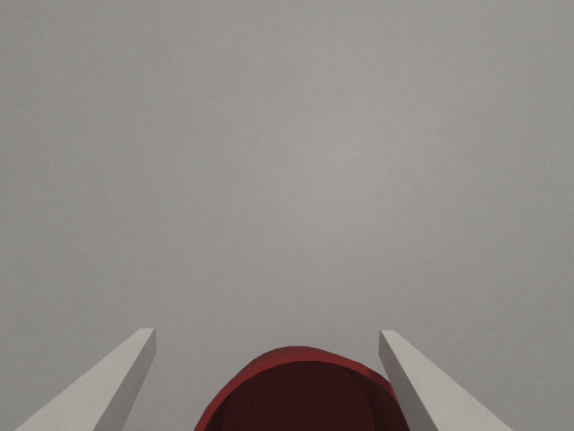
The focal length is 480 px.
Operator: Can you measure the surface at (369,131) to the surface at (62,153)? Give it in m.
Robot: 0.186 metres.
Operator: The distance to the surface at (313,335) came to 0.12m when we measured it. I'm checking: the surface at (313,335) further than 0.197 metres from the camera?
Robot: No.
